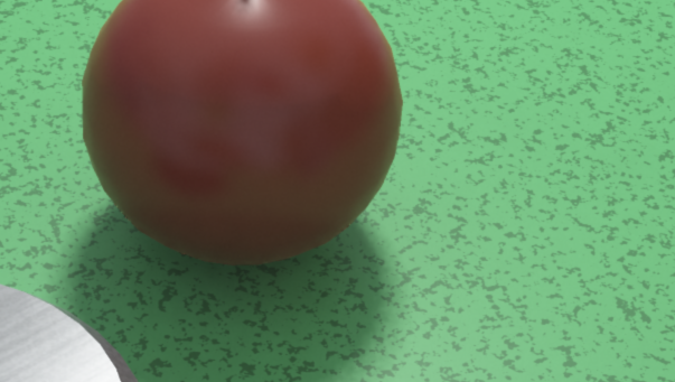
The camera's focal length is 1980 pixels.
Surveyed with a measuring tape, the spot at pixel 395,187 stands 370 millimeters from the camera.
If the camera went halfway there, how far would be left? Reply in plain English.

That comes to 185 millimeters.

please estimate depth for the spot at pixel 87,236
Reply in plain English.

Seen from the camera, the spot at pixel 87,236 lies at a depth of 352 millimeters.

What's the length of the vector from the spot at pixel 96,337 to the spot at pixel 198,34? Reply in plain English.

The segment joining the spot at pixel 96,337 and the spot at pixel 198,34 has a length of 57 millimeters.

